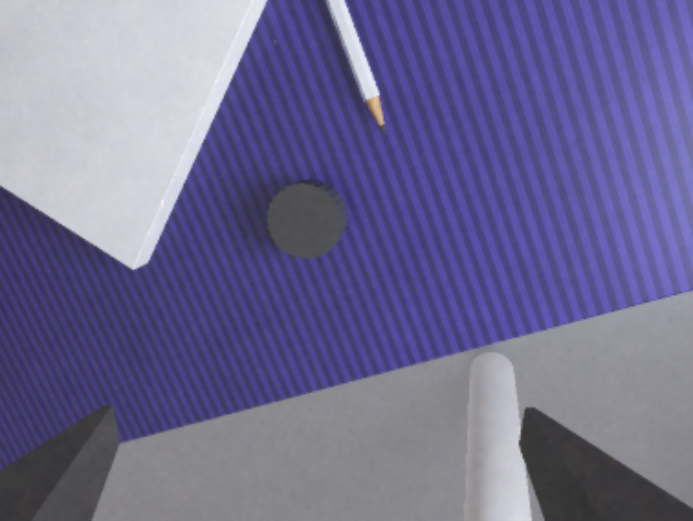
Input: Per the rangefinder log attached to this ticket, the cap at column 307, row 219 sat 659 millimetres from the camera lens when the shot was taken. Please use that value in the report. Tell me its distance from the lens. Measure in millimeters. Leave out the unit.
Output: 659
